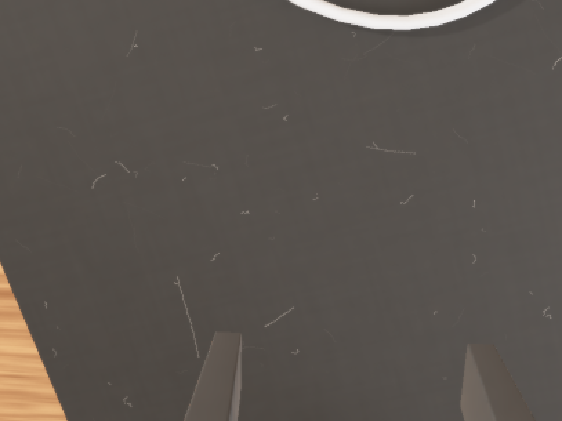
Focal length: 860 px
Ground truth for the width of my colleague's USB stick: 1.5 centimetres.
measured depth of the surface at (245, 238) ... 42 centimetres
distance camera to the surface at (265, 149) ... 40 centimetres
